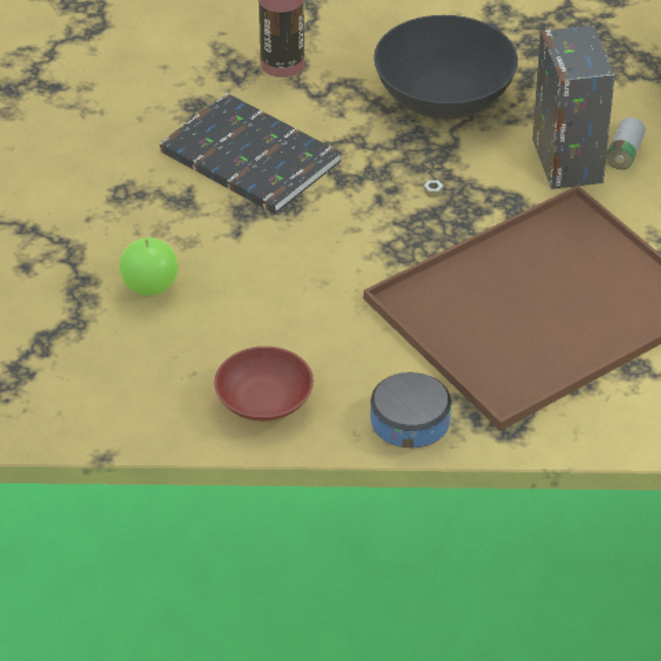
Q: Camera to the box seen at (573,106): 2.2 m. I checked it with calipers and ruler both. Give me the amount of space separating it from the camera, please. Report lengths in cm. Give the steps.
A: Distance from the camera ≈ 220.0 cm (from the question)
Answer: 220.0 cm
